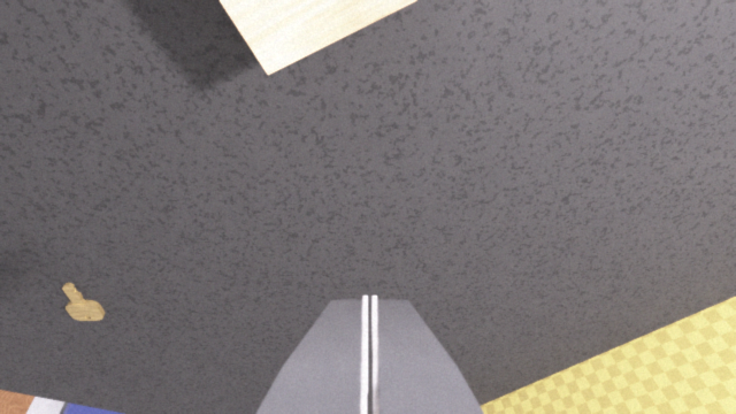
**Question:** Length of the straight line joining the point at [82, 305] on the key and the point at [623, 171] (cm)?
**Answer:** around 40 cm

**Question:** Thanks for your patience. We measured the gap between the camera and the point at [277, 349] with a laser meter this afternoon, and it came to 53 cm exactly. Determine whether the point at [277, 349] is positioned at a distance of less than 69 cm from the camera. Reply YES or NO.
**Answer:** YES

